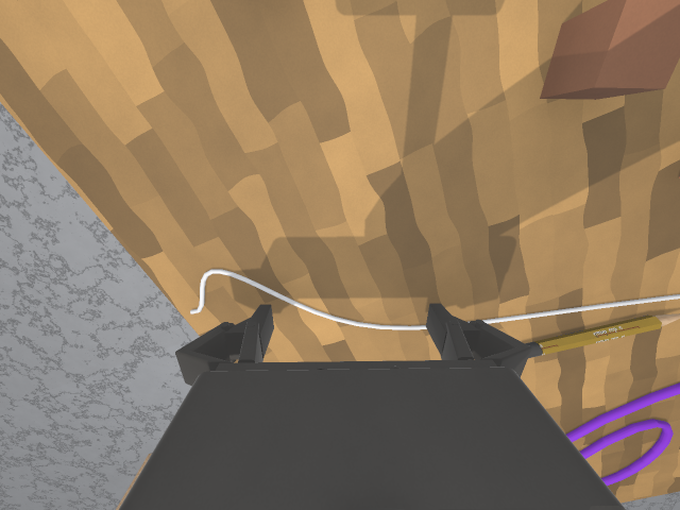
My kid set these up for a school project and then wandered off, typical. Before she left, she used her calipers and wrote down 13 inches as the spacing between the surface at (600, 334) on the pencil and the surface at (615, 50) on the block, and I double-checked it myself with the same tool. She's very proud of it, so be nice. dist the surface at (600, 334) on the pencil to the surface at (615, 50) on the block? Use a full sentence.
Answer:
In the real scene, the surface at (600, 334) on the pencil and the surface at (615, 50) on the block are separated by 13 inches, point to point.
